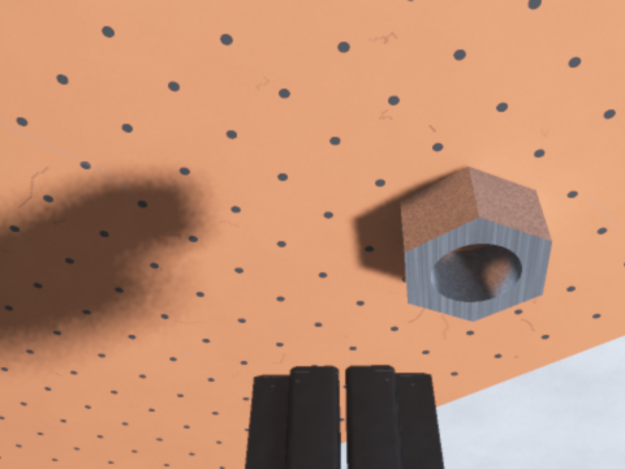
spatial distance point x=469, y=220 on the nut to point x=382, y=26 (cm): 5.3
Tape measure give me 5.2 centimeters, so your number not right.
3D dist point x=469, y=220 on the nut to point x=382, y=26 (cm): 5.2
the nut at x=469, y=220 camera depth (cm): 15.9
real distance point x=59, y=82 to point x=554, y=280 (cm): 15.7
